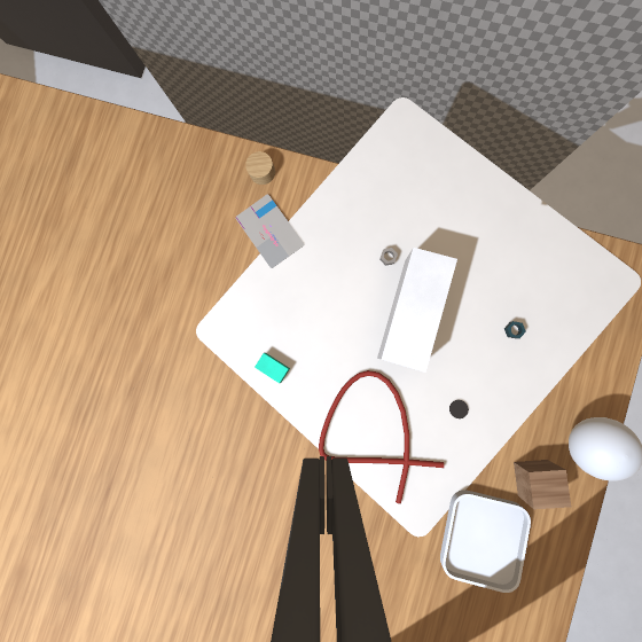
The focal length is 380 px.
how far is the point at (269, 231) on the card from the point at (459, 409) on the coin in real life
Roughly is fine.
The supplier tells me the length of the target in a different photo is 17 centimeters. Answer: 33 centimeters
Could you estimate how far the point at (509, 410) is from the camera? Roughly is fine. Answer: 46 centimeters
